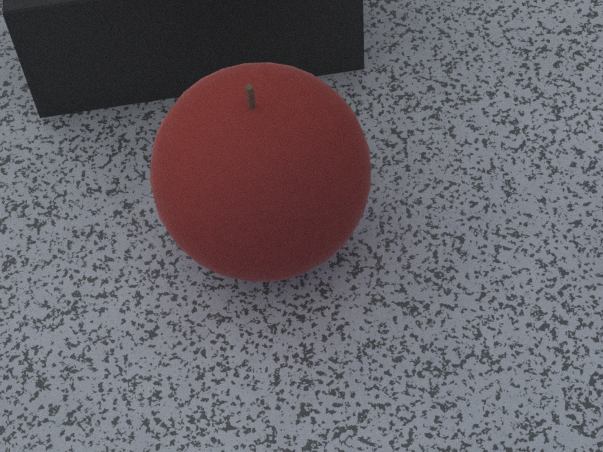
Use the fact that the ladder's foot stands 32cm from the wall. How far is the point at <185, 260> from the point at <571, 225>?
14.9cm

